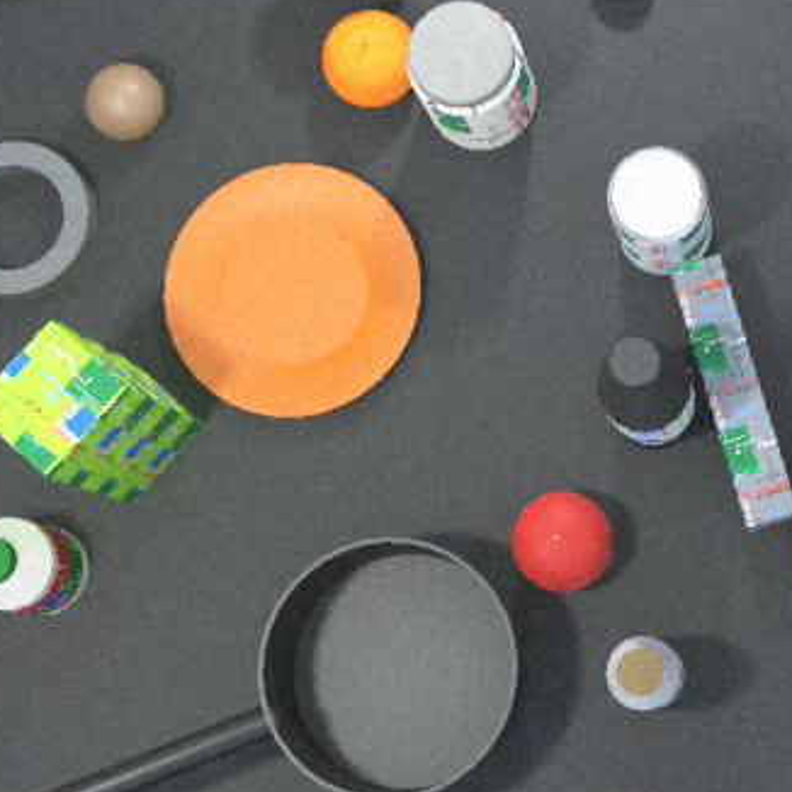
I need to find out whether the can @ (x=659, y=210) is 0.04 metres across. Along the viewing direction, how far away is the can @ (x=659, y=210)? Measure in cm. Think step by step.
Real size ≈ 6.3 cm
Edge pixels: (615, 225), (705, 195)
Size in pixels = √((705 − 615)² + (225 − 195)²) = 95 px
Focal length ≈ 2380 px
Distance from the camera = focal length × real size ÷ size in pixels = 2380 × 6.3 ÷ 95 = 157.8 cm
